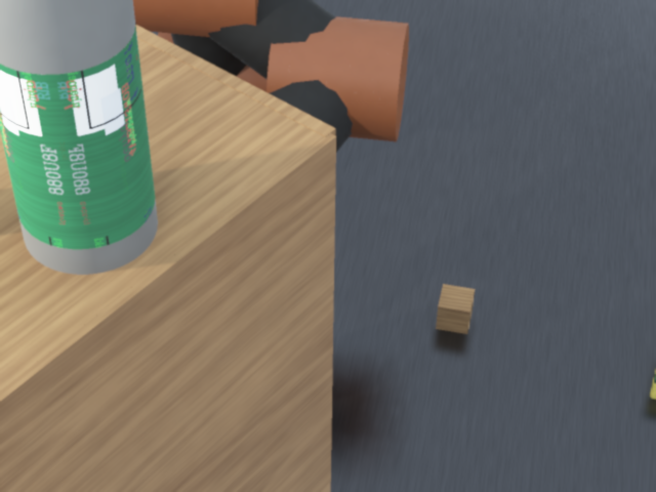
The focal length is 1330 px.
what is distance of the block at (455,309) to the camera 1.219 m
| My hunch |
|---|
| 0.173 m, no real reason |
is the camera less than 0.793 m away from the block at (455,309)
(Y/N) N
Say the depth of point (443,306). 1.221 m
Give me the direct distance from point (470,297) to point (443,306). 0.029 m
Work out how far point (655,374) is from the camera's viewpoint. 1.171 m
